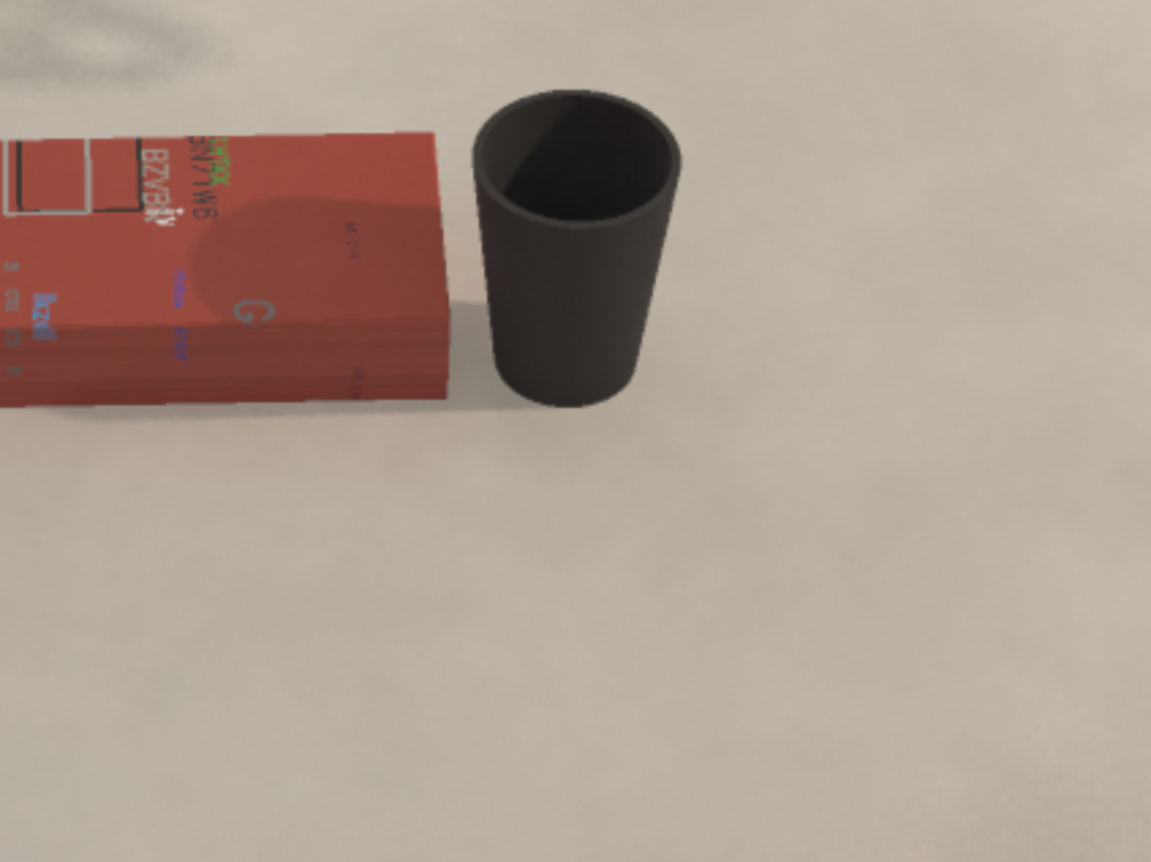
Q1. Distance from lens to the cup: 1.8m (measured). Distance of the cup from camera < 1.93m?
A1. Yep.

